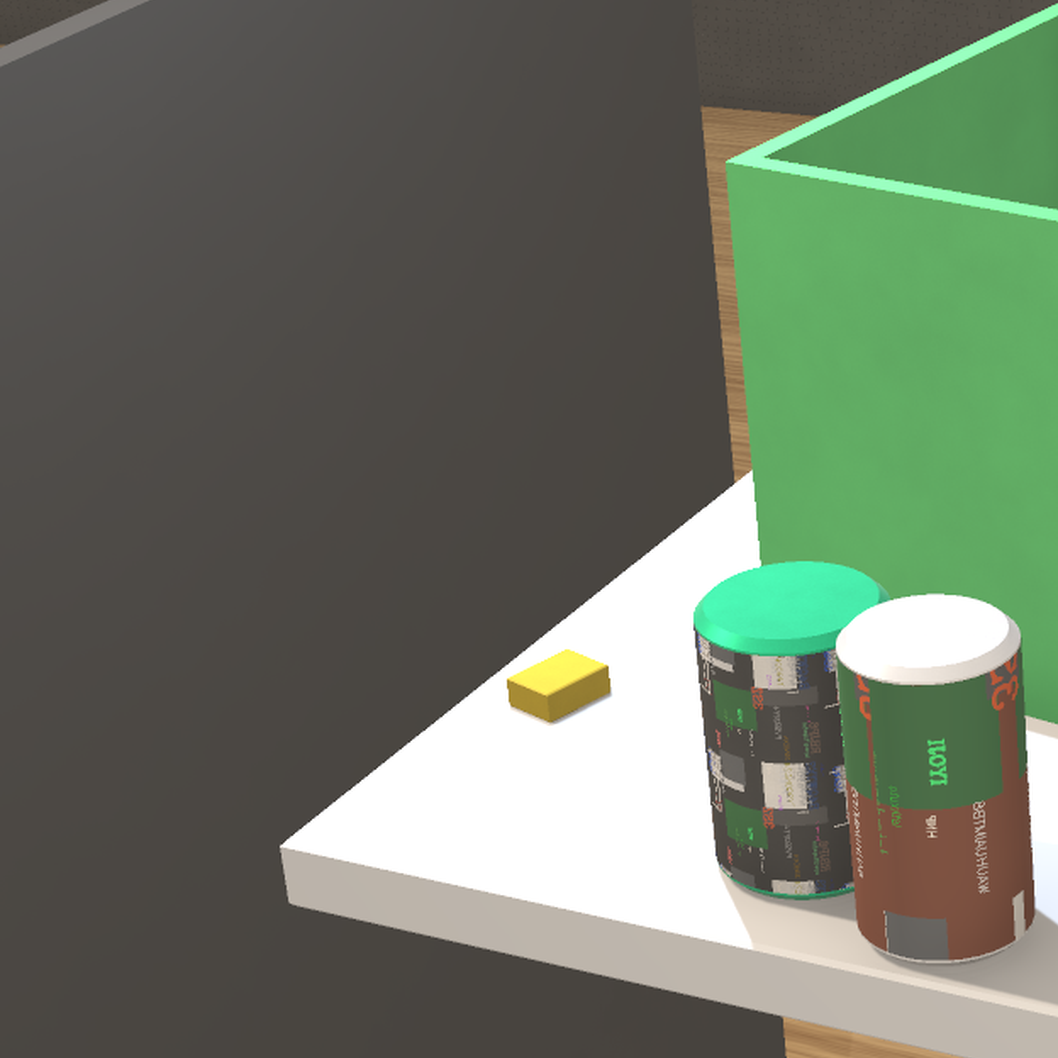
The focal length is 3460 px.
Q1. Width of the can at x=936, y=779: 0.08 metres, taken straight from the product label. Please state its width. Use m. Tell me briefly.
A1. 0.08 metres

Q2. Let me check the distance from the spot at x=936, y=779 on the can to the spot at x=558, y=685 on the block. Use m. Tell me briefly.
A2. Straight line: 0.34 metres.

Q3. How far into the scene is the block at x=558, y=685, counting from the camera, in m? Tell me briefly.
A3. Depth: 1.79 metres.

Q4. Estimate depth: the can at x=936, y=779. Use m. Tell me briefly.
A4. It's 1.5 metres away.

